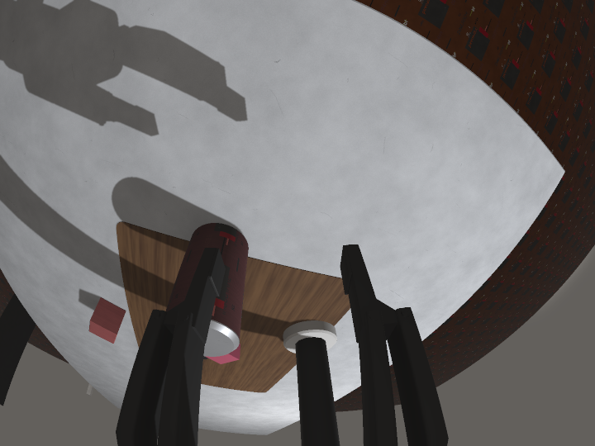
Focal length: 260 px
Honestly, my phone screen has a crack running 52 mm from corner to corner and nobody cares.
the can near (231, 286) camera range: 208 mm.
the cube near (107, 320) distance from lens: 320 mm.
